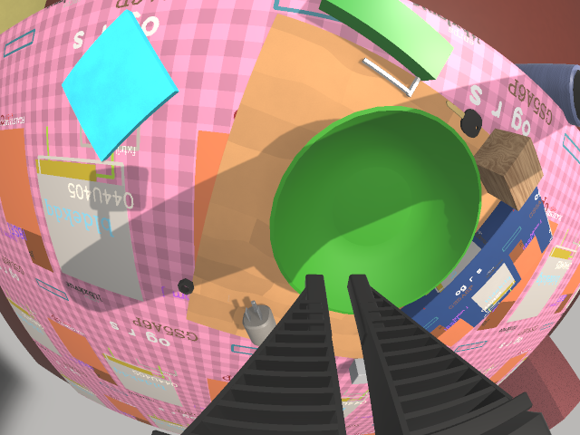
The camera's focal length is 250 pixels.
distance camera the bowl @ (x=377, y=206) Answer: 21 centimeters.
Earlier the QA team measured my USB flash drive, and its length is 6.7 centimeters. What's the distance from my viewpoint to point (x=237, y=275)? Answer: 24.7 centimeters.
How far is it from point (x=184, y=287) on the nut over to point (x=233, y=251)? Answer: 8.1 centimeters.
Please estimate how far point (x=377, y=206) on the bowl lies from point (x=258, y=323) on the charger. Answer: 16.5 centimeters.
